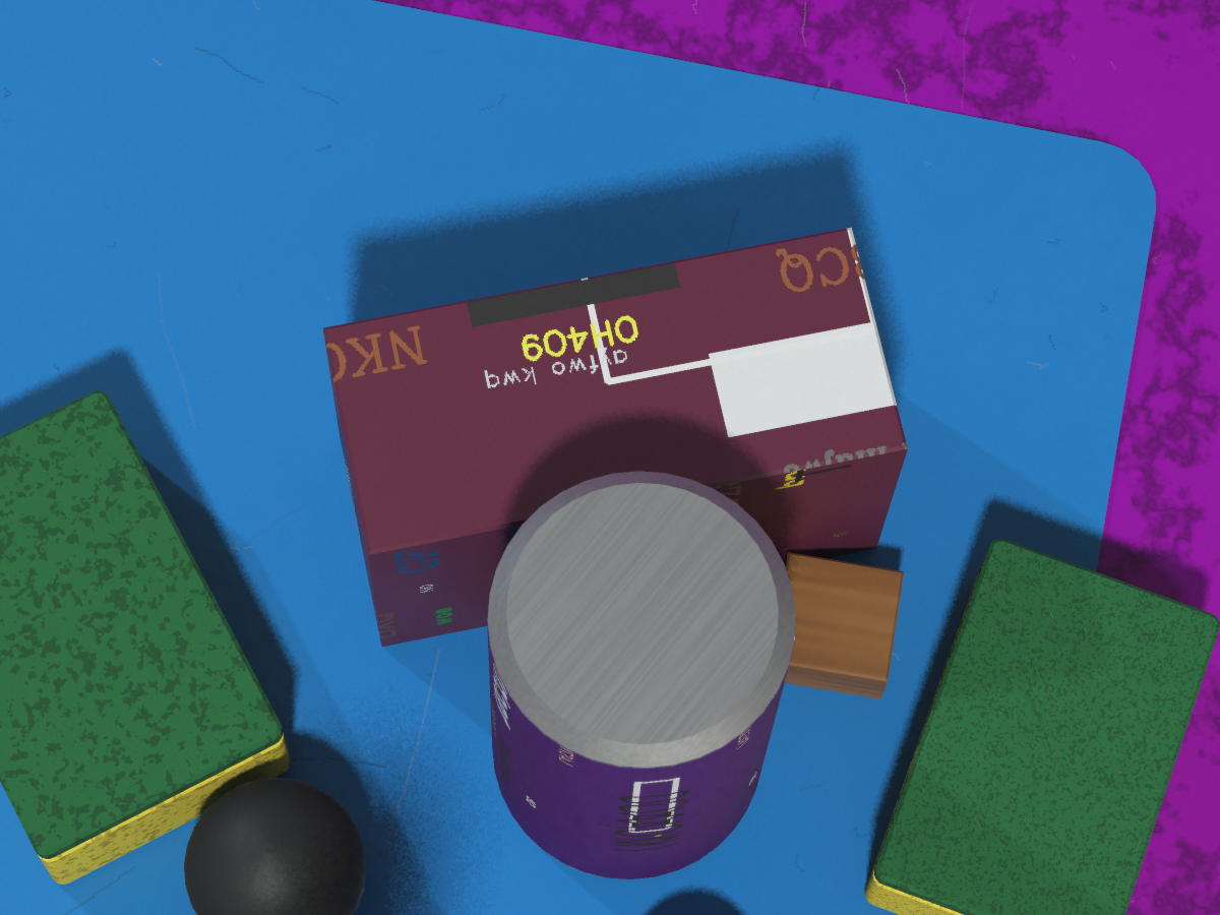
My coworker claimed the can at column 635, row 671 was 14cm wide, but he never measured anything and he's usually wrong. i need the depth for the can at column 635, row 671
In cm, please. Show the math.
True size: about 6.3 cm
Edge pixels: (488, 638), (775, 710)
Size in the image = sqrt((775 - 488)^2 + (710 - 638)^2) = 296 px
Focal length: about 3490 px
Distance = focal length * true size / size in the image = 3490 * 6.3 / 296 = 74.3 cm
